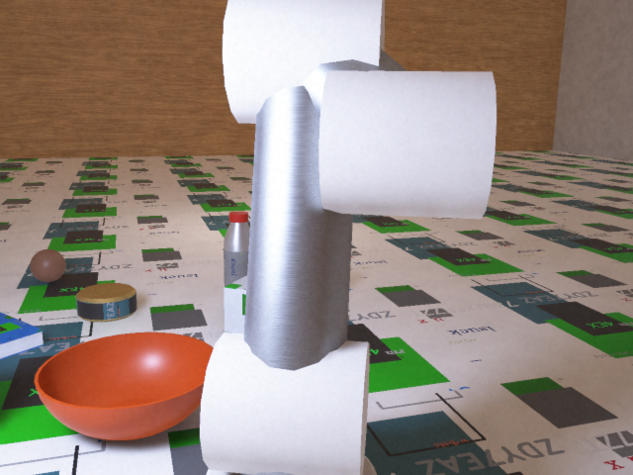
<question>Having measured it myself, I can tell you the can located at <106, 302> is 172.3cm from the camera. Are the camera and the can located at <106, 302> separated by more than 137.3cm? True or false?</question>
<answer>True</answer>
